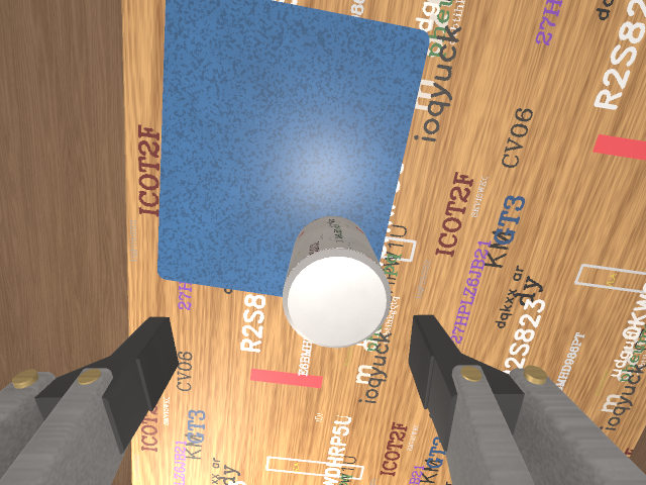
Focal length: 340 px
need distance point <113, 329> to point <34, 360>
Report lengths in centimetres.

approx 28.9 cm

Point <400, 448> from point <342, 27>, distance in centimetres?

Somewhere around 44.6 cm.

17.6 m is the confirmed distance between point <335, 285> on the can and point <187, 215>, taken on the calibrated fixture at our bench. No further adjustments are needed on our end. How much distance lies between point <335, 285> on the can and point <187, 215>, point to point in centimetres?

That 17.6 m doesn't fit this picture. I'd estimate 17.6 cm.

